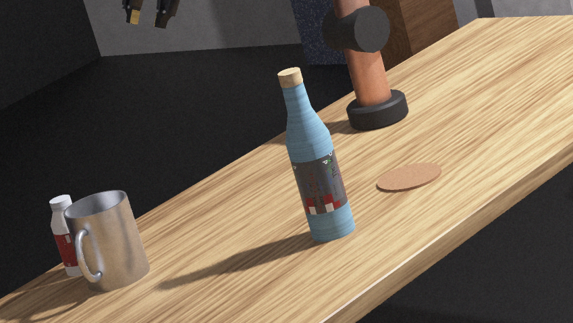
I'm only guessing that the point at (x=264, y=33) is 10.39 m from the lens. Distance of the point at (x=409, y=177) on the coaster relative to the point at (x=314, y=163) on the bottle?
Looks like 0.22 m.
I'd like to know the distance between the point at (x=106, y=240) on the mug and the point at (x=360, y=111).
Straight line: 0.54 m.
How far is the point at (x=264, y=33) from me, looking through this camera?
I'd estimate 5.94 m.
